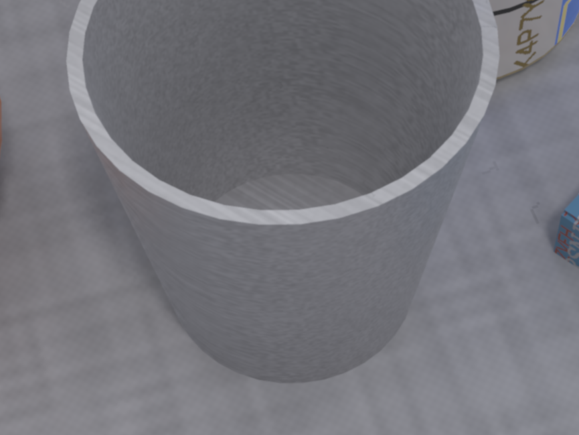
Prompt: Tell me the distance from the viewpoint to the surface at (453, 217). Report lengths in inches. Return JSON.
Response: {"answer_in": 14.7}

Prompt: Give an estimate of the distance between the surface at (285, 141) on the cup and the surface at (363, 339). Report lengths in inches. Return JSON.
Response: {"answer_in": 2.2}

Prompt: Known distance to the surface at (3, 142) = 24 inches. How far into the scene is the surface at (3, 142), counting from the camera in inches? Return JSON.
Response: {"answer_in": 24}

